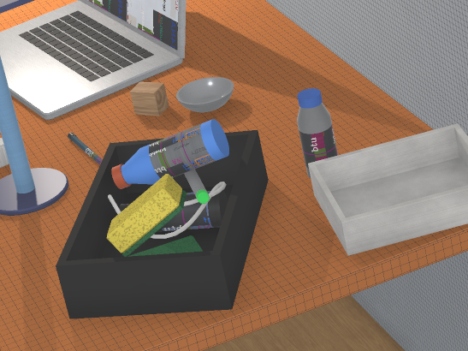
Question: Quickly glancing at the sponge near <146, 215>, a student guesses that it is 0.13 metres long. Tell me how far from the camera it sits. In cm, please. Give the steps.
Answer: Physical size ≈ 10.5 cm
Opposite edges: (113, 243), (180, 186)
Size in the image = √((180 - 113)² + (243 - 186)²) = 88 px
Focal length ≈ 1870 px
Distance = focal length · physical size / size in the image = 1870 · 10.5 / 88 = 223.1 cm
